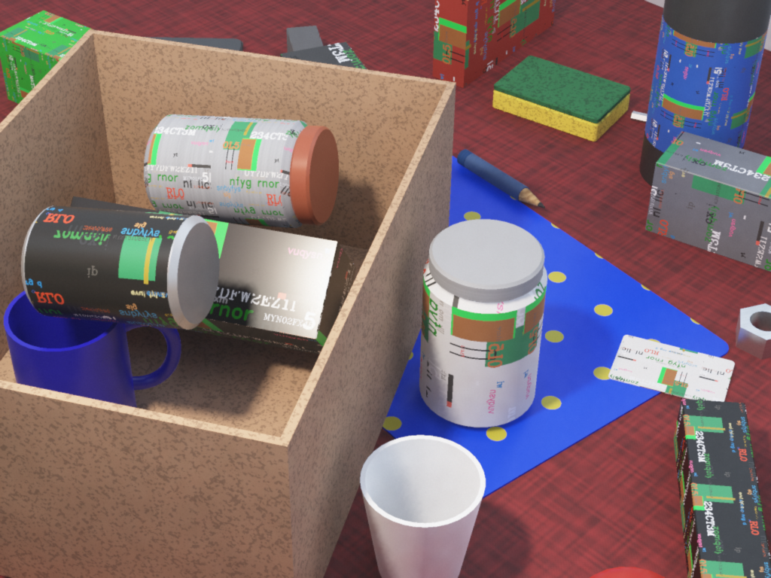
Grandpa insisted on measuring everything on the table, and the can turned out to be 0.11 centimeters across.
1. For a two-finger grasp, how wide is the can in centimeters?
It looks closer to 7 centimeters, so I'd double-check that 0.11 centimeters.
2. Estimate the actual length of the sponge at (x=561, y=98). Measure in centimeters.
Roughly 12 centimeters
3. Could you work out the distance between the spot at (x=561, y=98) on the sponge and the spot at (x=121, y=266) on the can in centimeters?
Roughly 58 centimeters
